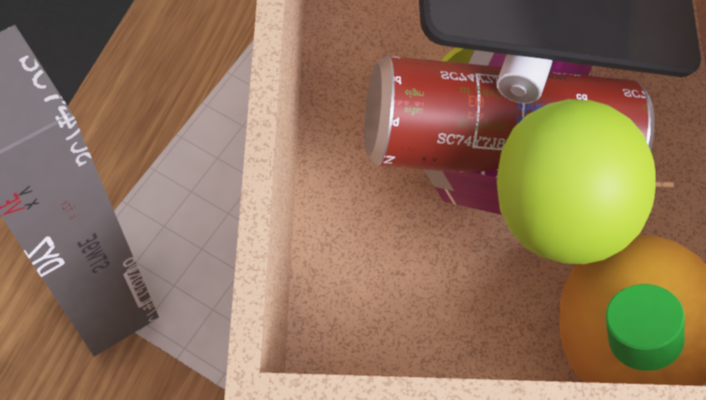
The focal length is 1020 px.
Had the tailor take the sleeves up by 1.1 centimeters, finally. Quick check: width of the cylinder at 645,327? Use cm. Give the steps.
Depth: about 42.0 cm
Endpoints: (607, 327), (684, 327)
Apparent span = 684 - 607 = 77 px
Actual span = depth * apparent span / focal length = 42.0 * 77 / 1020 = 3.2 cm
